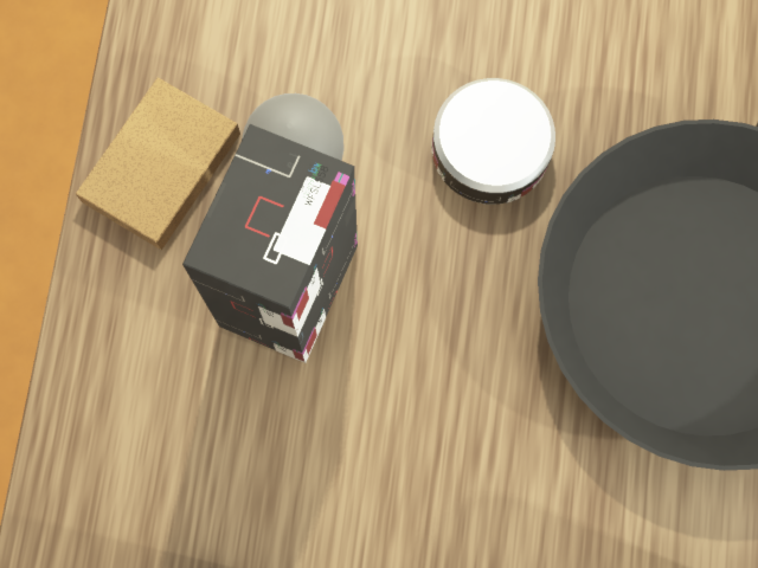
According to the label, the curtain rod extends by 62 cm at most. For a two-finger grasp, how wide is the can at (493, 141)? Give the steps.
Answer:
Distance from the camera: about 82.4 cm
Edge pixels: (432, 141), (554, 141)
Size in pixels = 554 - 432 = 122 px
Focal length: about 1190 px
Real size = distance from the camera * size in pixels / focal length = 82.4 * 122 / 1190 = 8.4 cm
